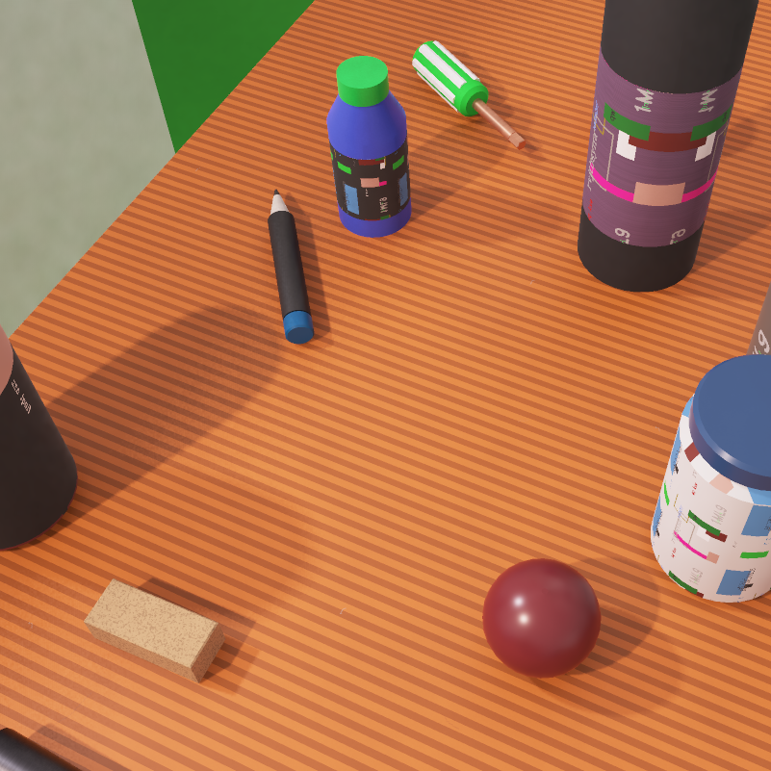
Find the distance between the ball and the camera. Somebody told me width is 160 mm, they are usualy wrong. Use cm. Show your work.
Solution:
Actual size ≈ 5.5 cm
Edge pixels: (499, 575), (583, 660)
Size in pixels = √((583 − 499)² + (660 − 575)²) = 120 px
Focal length ≈ 1080 px
Distance from the camera = focal length × actual size ÷ size in pixels = 1080 × 5.5 ÷ 120 = 49.5 cm
